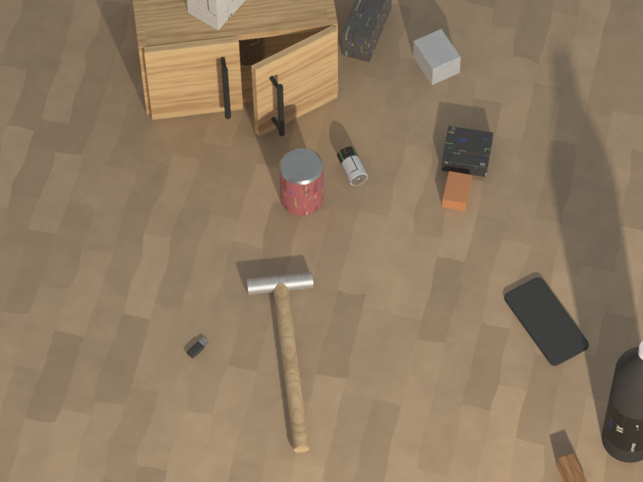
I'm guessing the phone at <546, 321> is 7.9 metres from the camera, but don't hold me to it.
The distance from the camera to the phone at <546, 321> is 4.07 metres.
